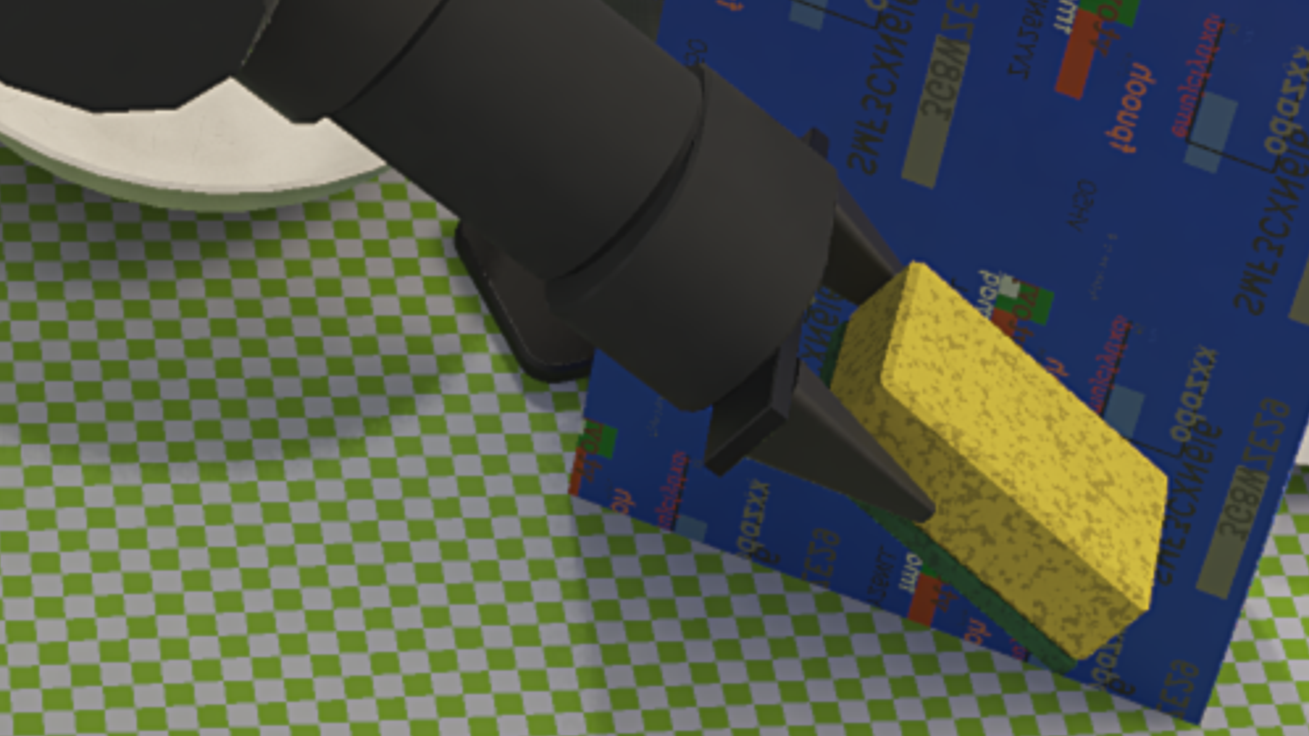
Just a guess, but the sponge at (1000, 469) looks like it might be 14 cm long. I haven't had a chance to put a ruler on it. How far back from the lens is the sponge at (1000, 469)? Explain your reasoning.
Actual span: about 10.4 cm
Edge pixels: (831, 333), (1145, 608)
Apparent span = sqrt((1145 - 831)^2 + (608 - 333)^2) = 417 px
Focal length: about 4540 px
Distance = focal length * actual span / apparent span = 4540 * 10.4 / 417 = 113.2 cm
